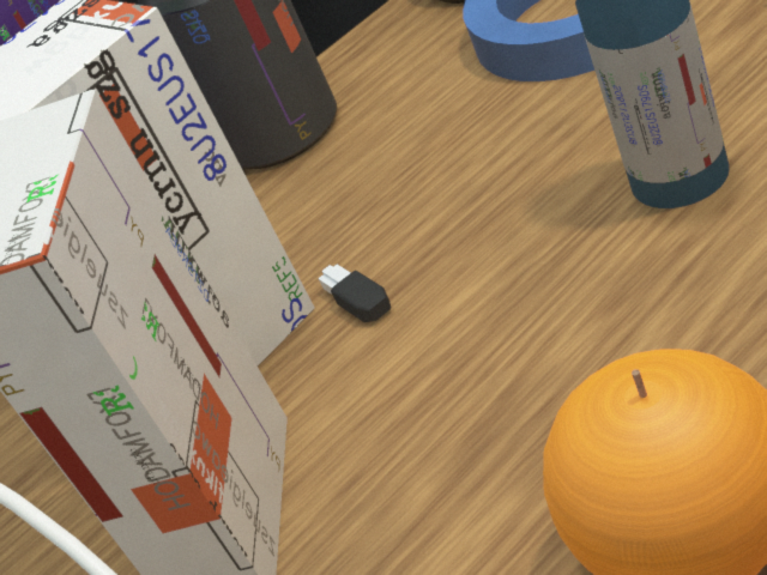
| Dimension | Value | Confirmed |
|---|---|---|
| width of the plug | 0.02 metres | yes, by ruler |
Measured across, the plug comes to 0.02 metres.
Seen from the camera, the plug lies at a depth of 0.69 metres.
